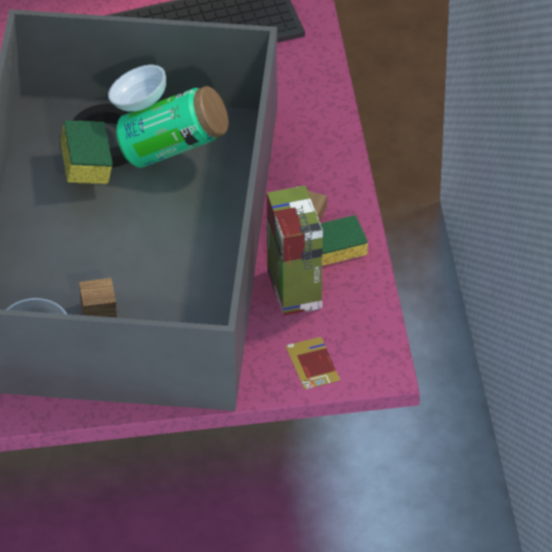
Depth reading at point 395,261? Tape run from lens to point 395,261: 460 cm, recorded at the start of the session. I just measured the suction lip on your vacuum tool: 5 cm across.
460 cm.
